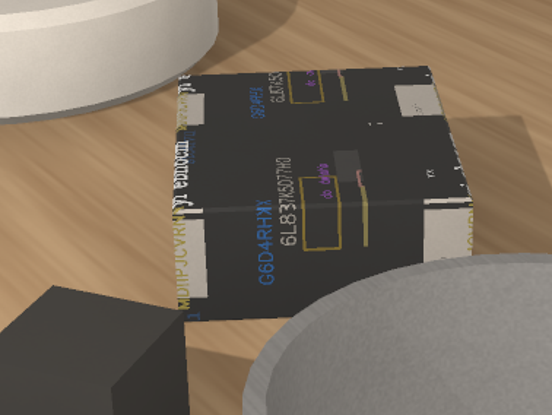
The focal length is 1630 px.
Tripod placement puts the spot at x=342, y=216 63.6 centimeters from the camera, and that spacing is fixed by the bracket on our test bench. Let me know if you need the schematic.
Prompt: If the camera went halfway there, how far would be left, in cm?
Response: 31.8

